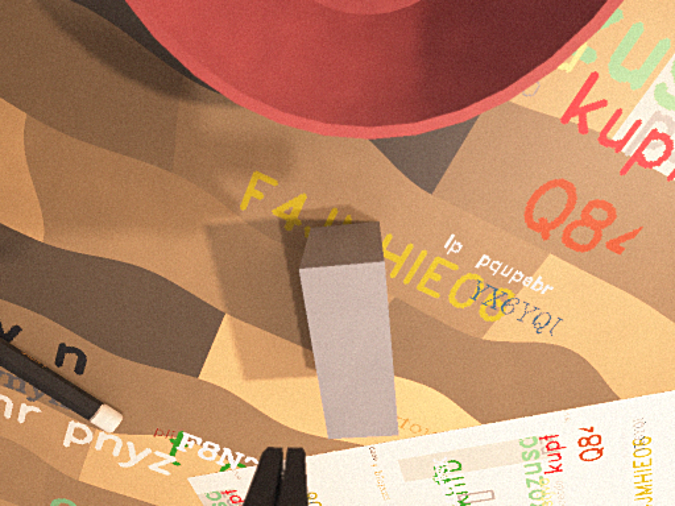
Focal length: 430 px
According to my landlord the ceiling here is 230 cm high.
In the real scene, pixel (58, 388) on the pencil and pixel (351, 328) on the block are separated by 14.7 cm, point to point.
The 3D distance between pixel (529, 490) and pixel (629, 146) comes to 17.2 cm.
